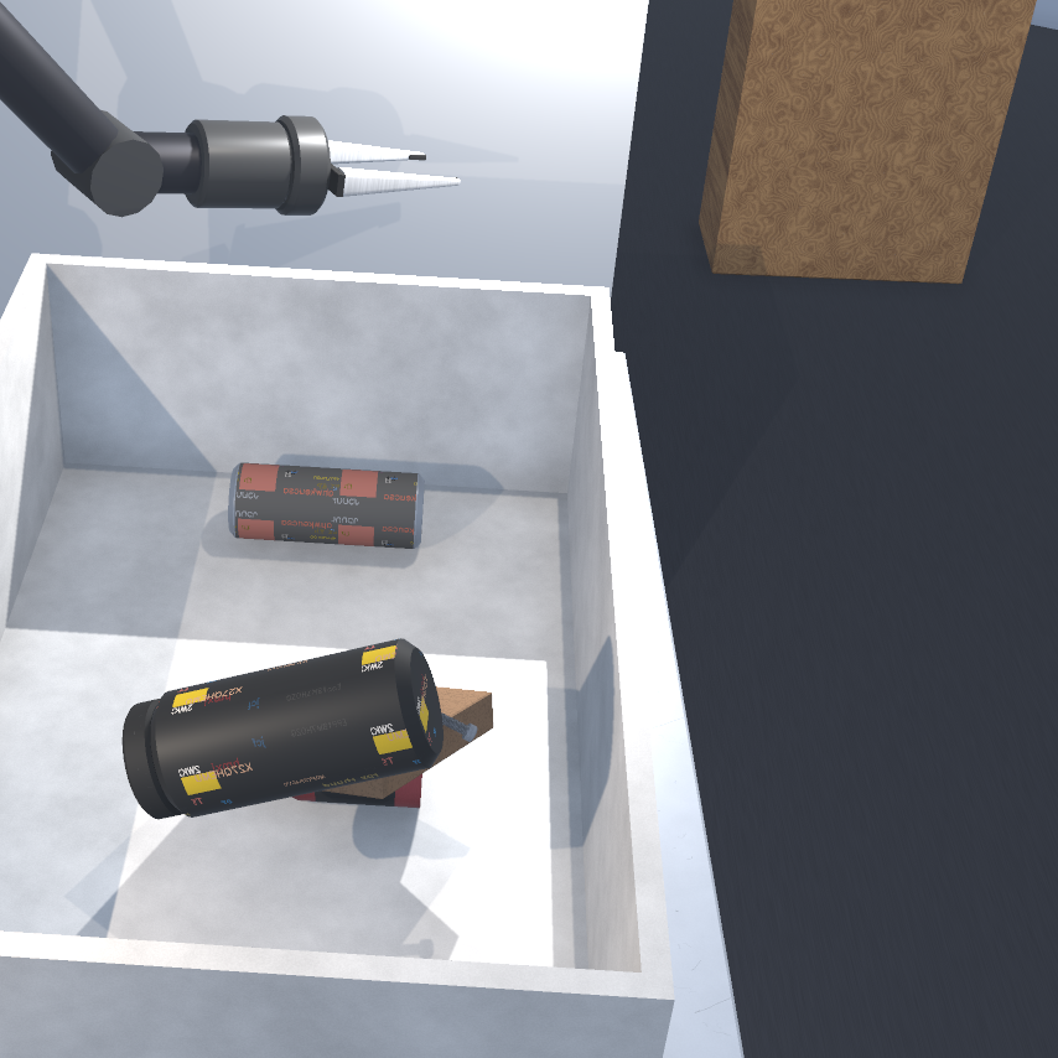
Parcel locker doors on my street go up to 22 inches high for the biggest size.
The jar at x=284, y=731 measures 2.5 inches across.
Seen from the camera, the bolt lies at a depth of 36.5 inches.
